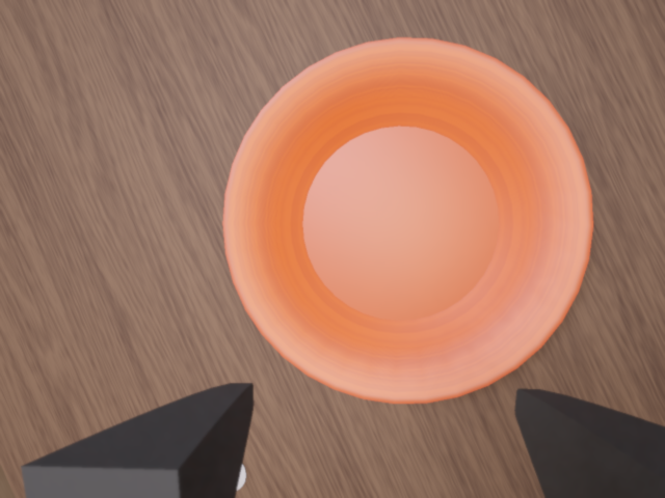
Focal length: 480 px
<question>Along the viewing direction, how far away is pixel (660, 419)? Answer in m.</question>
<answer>Measured from the camera, pixel (660, 419) is 0.264m away.</answer>
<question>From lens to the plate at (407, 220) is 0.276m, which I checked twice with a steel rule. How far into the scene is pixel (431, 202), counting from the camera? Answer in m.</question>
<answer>The distance between the lens and pixel (431, 202) is 0.273m.</answer>
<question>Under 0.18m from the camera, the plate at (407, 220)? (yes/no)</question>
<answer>no</answer>
